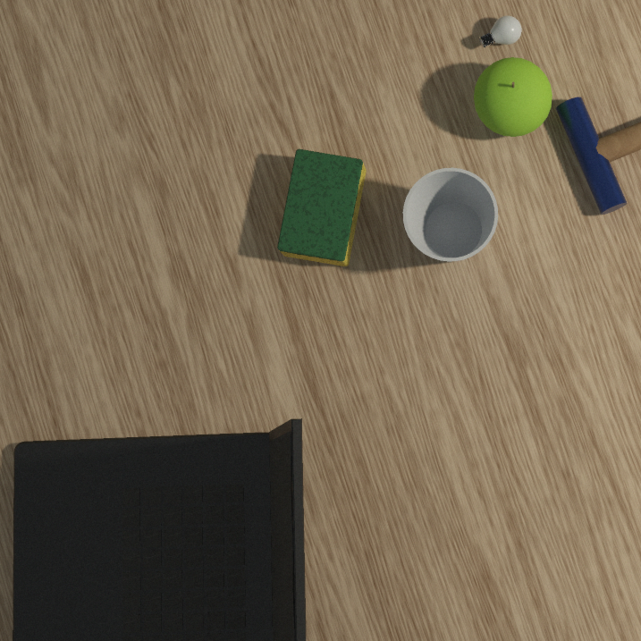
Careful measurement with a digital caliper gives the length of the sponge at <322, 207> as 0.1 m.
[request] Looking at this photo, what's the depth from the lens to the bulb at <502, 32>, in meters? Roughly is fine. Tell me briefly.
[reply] Depth: 1.2 m.
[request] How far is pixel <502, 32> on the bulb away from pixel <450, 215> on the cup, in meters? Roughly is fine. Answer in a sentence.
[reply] I get 0.2 m.
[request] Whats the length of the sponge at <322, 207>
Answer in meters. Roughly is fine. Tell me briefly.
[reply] From what you told me, 0.1 m.
